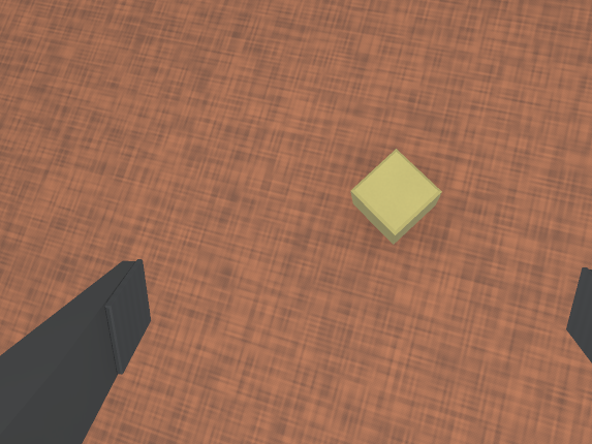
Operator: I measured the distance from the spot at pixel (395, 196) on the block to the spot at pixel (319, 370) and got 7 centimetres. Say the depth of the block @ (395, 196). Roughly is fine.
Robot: 17 centimetres
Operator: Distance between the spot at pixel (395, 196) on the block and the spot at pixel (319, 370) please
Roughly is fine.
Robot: 7 centimetres
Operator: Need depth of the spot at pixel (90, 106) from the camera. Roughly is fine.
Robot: 22 centimetres
